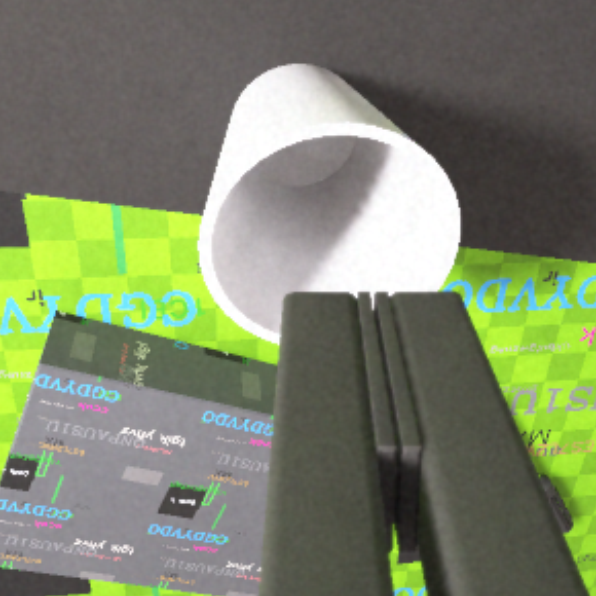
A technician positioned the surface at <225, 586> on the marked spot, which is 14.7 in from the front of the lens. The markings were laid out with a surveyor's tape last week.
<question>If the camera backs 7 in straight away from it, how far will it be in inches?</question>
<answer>21.7</answer>
